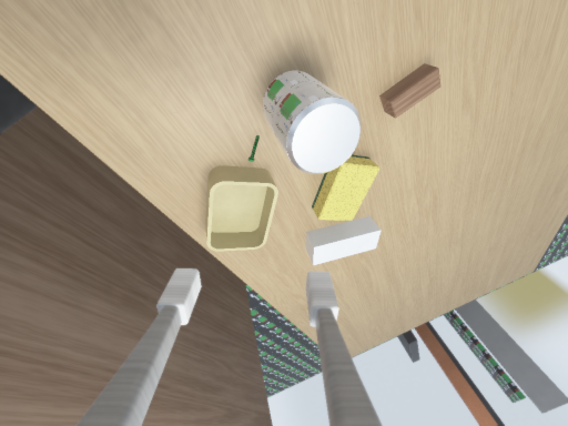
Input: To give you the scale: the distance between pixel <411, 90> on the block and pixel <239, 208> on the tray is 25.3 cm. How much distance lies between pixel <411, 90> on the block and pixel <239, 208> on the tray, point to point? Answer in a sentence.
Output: The vector from pixel <411, 90> on the block to pixel <239, 208> on the tray has a length of 25.3 cm.
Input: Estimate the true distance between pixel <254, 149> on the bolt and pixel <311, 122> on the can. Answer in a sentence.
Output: Between pixel <254, 149> on the bolt and pixel <311, 122> on the can, the distance is 11.8 cm.
